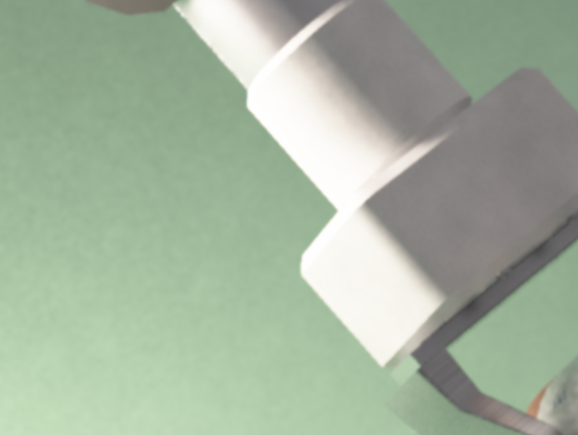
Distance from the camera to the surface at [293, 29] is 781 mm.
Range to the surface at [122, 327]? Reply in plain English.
Measured from the camera, the surface at [122, 327] is 1136 mm away.

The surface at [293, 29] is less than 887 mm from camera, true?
Yes

